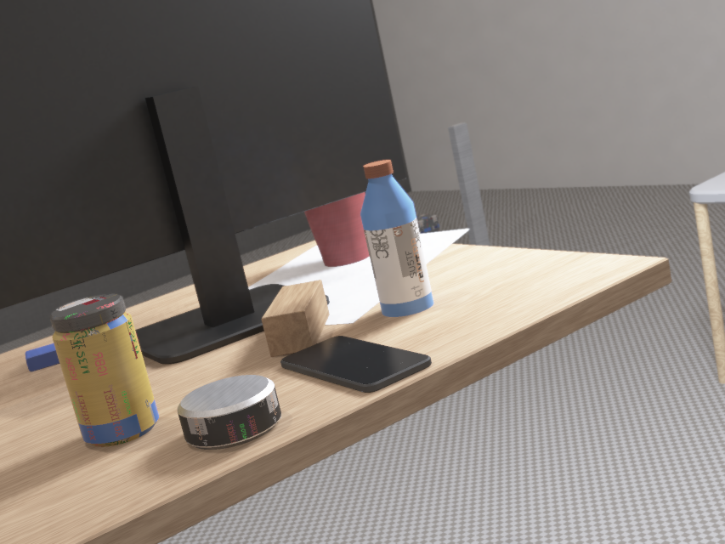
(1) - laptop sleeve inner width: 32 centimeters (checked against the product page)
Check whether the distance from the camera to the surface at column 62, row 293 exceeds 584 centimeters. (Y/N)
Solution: N
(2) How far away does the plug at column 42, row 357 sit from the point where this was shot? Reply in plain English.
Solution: The z-distance from the camera to the plug at column 42, row 357 is 122 centimeters.
